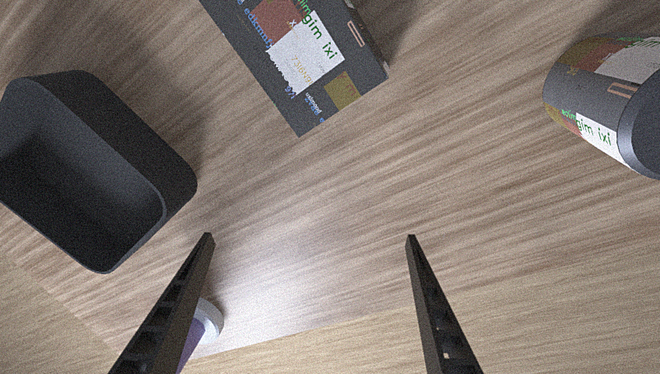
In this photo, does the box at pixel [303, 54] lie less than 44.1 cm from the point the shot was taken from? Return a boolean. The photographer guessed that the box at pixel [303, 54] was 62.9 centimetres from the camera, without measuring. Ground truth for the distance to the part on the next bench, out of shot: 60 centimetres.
true

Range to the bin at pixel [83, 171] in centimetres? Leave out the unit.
39.8

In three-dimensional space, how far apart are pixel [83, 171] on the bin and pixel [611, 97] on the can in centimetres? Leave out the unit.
52.6

